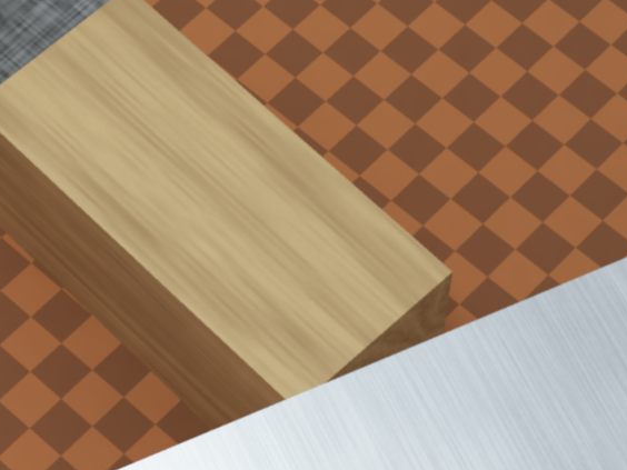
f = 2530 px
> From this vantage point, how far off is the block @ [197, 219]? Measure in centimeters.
67.8 cm.
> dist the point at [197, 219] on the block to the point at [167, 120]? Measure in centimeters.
3.2 cm.
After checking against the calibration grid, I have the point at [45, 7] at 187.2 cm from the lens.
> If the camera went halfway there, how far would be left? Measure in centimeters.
93.6 cm.
